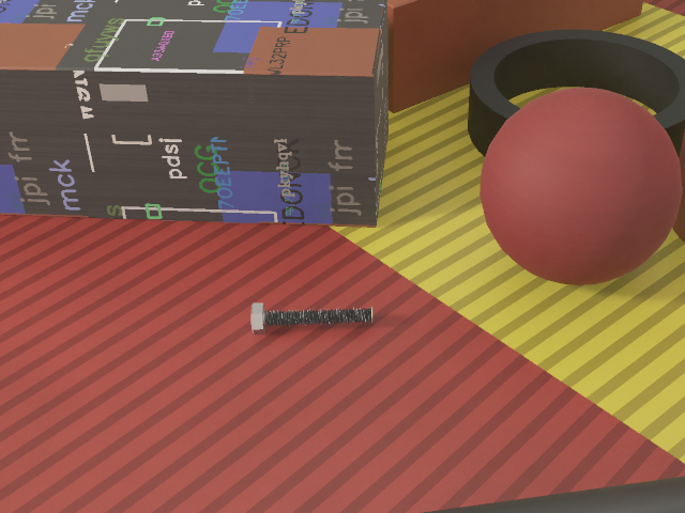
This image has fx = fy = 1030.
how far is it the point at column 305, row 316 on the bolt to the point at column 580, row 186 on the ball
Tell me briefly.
It comes to 0.099 m.

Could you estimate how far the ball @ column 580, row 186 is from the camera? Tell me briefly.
Its depth is about 0.316 m.

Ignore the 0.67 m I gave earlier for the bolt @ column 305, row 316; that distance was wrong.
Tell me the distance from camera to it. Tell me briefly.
About 0.341 m from the camera.

